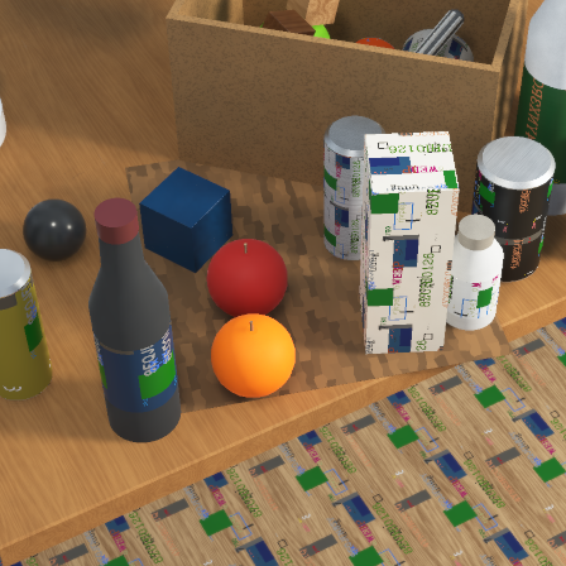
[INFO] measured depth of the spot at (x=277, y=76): 126.1 cm
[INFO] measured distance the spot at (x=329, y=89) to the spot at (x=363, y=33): 20.9 cm
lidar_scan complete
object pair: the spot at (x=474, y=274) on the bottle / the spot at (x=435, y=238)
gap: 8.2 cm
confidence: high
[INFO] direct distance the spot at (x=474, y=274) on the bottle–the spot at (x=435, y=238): 8.2 cm
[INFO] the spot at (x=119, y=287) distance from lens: 102.4 cm
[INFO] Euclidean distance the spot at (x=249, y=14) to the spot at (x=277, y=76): 22.7 cm
